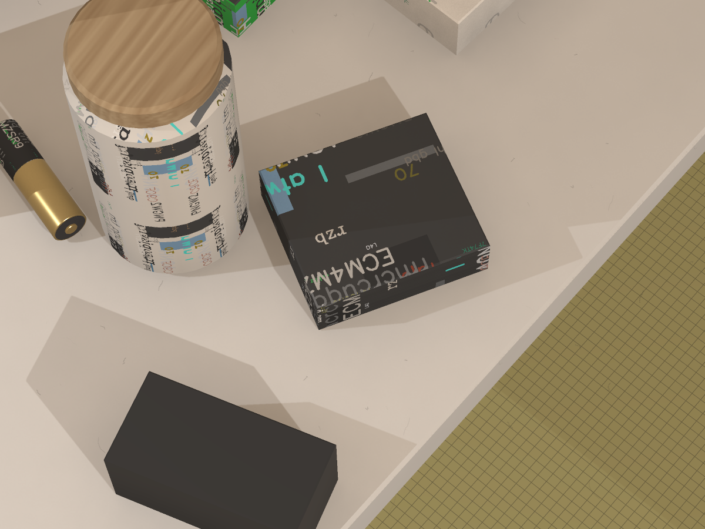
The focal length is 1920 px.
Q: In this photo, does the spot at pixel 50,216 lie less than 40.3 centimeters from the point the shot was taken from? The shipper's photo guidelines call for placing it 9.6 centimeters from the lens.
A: no
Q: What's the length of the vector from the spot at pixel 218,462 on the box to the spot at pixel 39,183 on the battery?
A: 18 centimeters
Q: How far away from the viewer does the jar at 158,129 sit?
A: 79.9 centimeters
